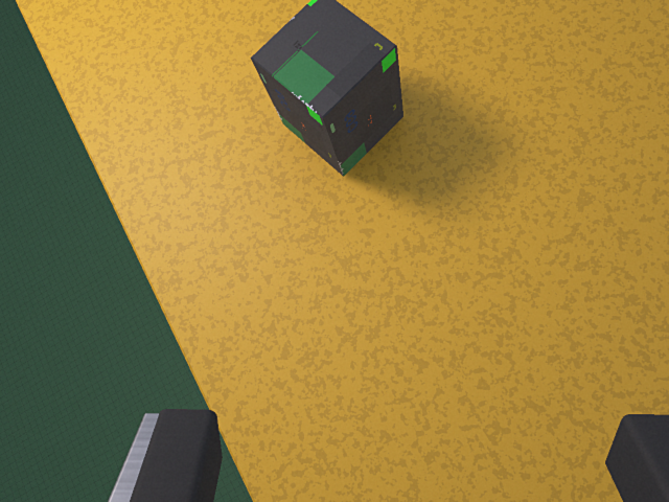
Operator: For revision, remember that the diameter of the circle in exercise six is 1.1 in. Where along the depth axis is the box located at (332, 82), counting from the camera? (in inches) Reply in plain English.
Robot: The distance between the lens and the box located at (332, 82) is 13.3 in.
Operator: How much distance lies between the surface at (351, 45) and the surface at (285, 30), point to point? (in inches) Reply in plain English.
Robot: Between the surface at (351, 45) and the surface at (285, 30), the distance is 1.7 in.
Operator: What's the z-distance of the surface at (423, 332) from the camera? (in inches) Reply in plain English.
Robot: The camera sees the surface at (423, 332) at a depth of 14.7 in.
